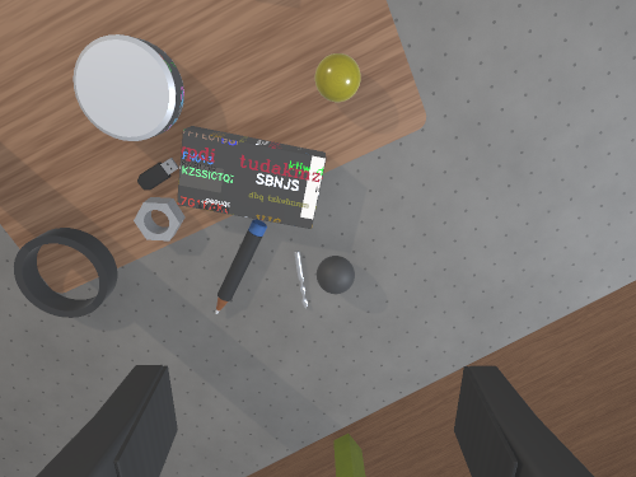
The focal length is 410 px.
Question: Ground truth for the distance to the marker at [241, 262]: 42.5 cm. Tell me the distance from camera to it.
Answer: 42.5 cm.

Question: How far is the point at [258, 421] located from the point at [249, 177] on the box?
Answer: 32.1 cm.

